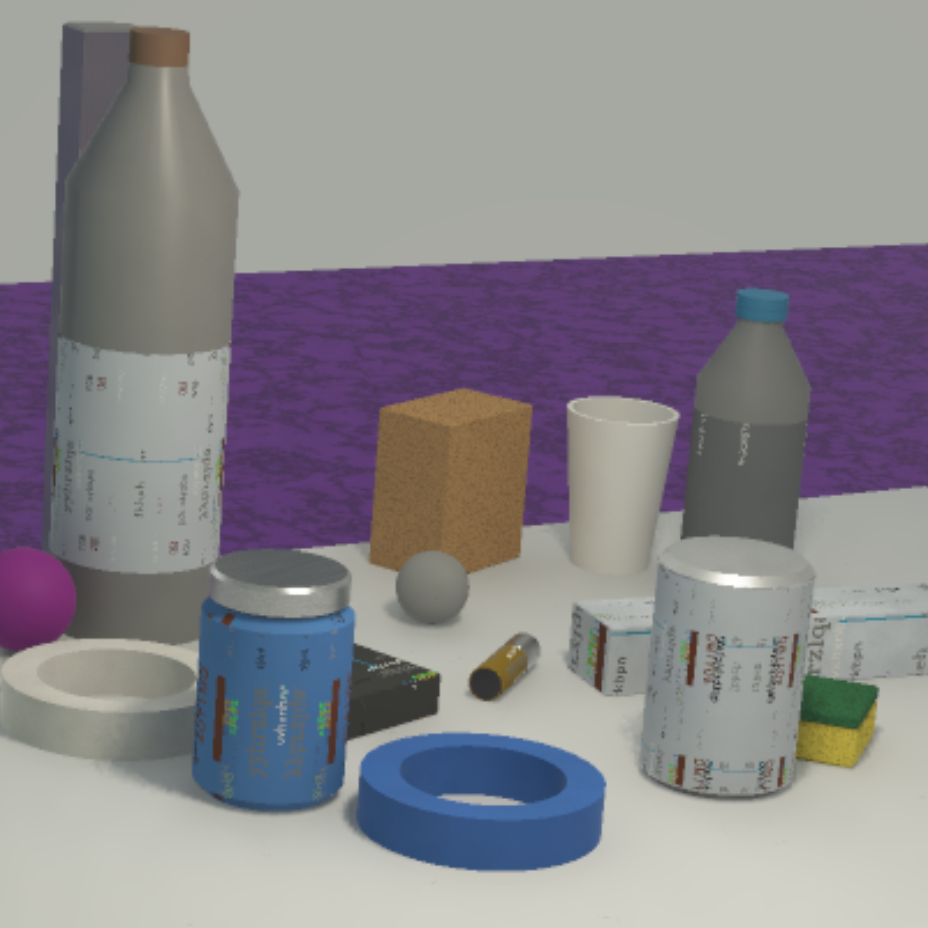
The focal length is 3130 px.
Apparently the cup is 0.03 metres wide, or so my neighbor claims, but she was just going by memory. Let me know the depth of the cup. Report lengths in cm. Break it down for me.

Actual span ≈ 5.3 cm
Opposite edges: (570, 484), (663, 484)
Span in pixels = 663 − 570 = 93 px
Distance = focal length × actual span / span in pixels = 3130 × 5.3 / 93 = 178.4 cm
